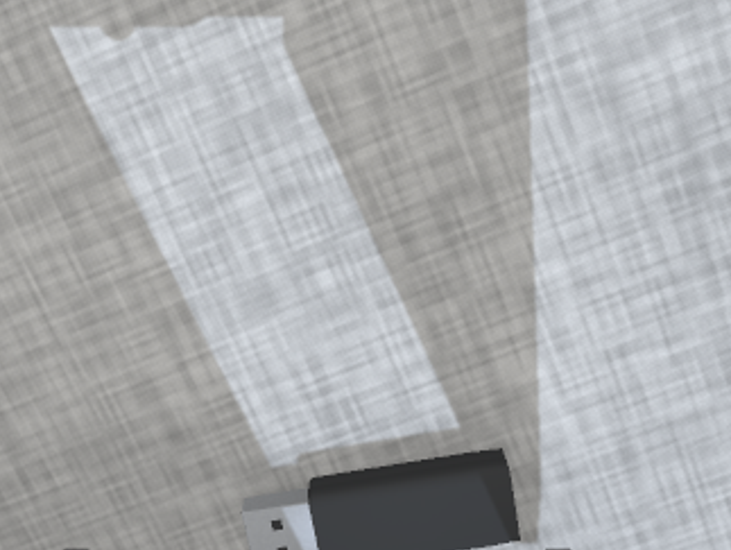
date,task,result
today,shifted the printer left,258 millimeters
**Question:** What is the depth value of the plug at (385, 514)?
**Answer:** approx. 133 millimeters

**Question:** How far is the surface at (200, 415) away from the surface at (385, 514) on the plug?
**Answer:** approx. 36 millimeters

